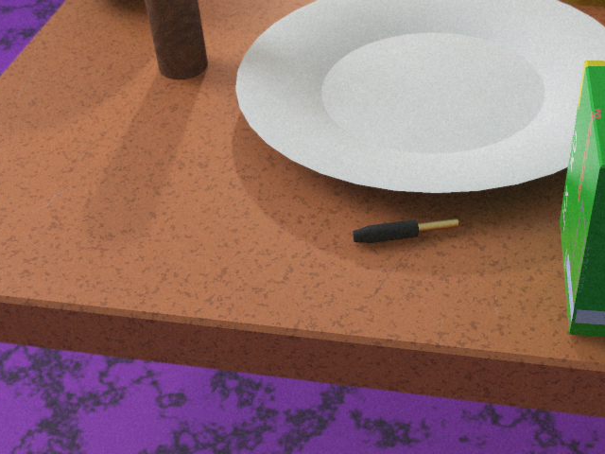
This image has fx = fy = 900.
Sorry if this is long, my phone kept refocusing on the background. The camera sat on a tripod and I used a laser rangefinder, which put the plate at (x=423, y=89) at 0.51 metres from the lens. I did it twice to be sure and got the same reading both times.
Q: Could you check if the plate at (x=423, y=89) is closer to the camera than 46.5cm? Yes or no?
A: no
